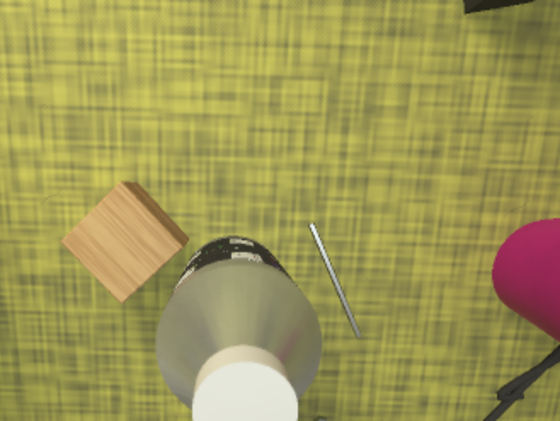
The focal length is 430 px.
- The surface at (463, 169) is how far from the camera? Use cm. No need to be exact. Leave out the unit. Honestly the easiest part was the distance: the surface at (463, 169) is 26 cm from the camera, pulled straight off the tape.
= 26
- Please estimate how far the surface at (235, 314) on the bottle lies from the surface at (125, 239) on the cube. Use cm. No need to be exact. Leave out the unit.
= 10
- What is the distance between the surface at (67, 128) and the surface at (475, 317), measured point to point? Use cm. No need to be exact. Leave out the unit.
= 26
